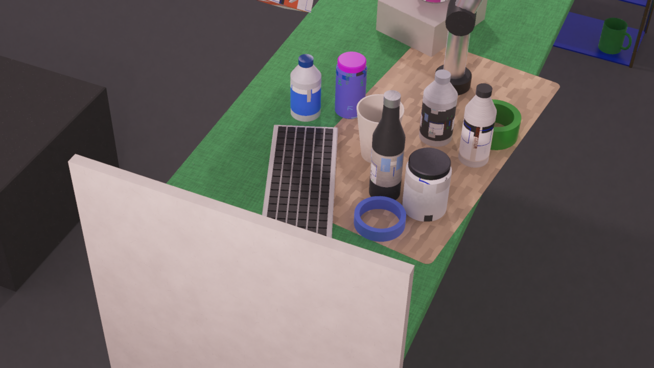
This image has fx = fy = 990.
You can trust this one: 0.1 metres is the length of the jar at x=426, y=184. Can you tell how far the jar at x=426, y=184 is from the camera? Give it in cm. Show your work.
Real size = 10.0 cm (from the question)
Opposite edges: (423, 221), (430, 147)
Size in pixels = √((430 − 423)² + (221 − 147)²) = 74 px
Depth = focal length × real size / size in pixels = 990 × 10.0 / 74 = 133.8 cm
